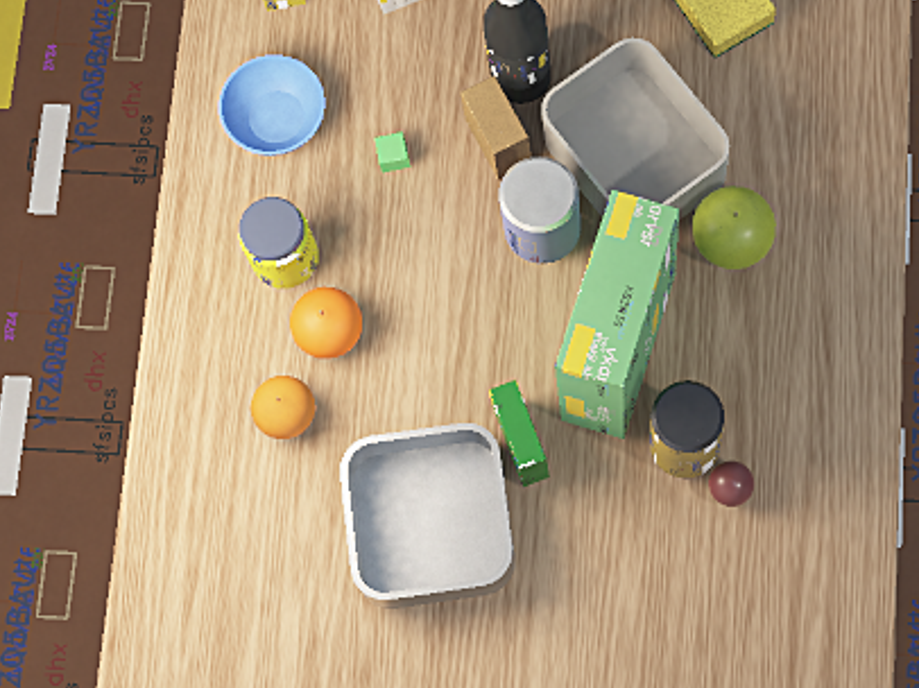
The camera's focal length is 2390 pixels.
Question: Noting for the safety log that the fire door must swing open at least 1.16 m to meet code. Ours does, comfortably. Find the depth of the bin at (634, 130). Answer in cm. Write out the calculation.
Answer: Actual size ~ 14.3 cm
Edges: (577, 186), (691, 93)
Size in pixels = sqrt((691 - 577)**2 + (186 - 93)**2) = 147 px
Distance = focal length * actual size / size in pixels = 2390 * 14.3 / 147 = 232.5 cm
